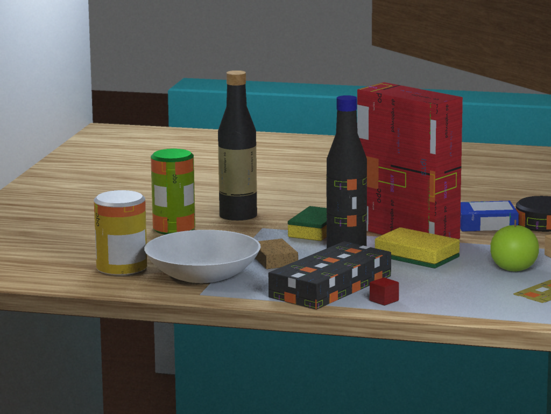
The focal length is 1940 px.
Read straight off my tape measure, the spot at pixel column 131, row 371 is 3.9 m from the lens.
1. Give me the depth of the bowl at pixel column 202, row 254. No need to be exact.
The bowl at pixel column 202, row 254 has a depth from the camera of 2.3 m.
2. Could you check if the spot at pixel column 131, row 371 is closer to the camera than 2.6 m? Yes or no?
No
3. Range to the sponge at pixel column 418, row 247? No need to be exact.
The sponge at pixel column 418, row 247 is at a depth of 2.3 m.
